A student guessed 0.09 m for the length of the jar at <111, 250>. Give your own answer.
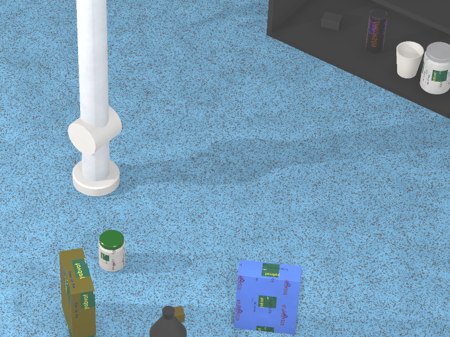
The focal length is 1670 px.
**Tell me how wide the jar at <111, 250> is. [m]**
about 0.07 m

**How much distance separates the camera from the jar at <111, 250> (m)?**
about 4.34 m

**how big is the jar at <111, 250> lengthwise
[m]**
about 0.11 m

